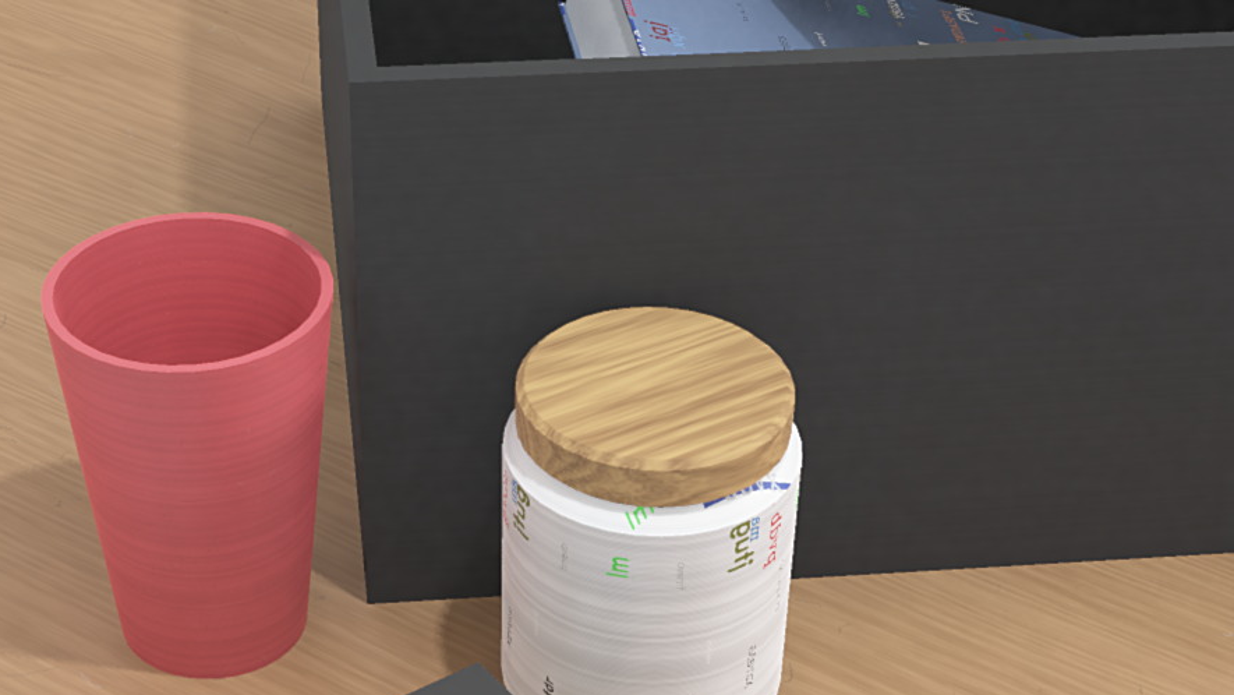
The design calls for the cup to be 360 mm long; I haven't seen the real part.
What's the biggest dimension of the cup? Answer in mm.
Estimated 128 mm.
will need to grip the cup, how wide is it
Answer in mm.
Close to 65 mm.
